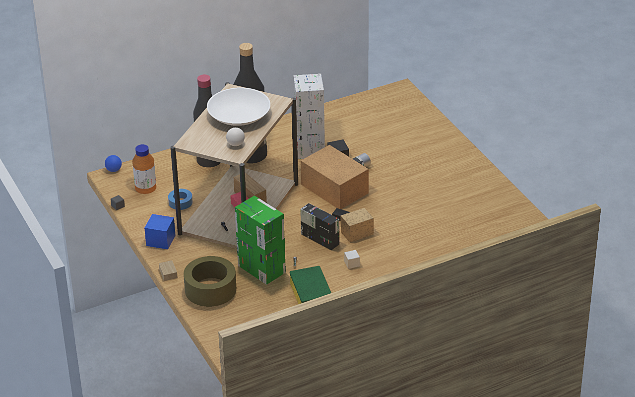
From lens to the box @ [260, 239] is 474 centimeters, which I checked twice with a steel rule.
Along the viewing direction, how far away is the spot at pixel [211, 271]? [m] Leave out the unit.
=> 4.84
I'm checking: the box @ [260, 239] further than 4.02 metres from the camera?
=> yes
